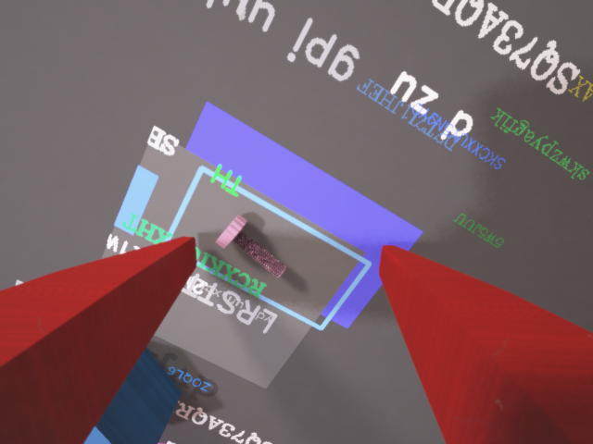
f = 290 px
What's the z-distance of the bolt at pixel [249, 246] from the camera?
114 mm
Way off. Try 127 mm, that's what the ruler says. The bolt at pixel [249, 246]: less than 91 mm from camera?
no
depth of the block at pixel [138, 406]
140 mm
